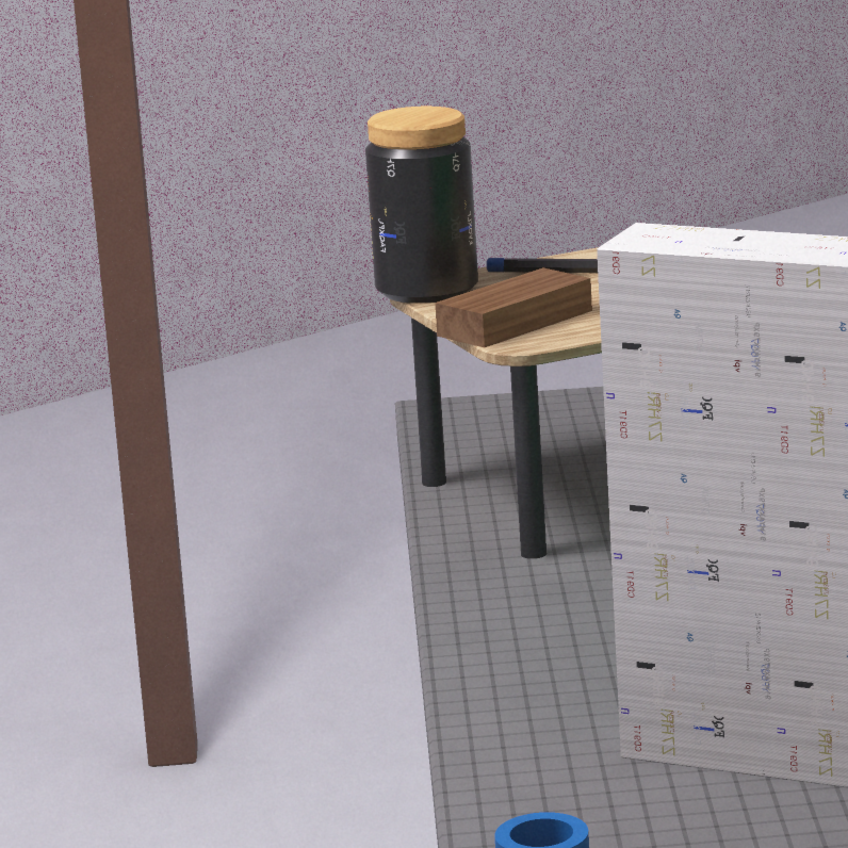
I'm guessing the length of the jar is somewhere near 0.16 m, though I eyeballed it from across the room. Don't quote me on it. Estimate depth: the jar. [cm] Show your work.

Actual span ≈ 12.8 cm
Opposite edges: (415, 106), (427, 302)
Span in the image = √((427 − 415)² + (302 − 106)²) = 196 px
Focal length ≈ 3150 px
Depth = focal length × actual span ÷ span in the image = 3150 × 12.8 ÷ 196 = 205.7 cm
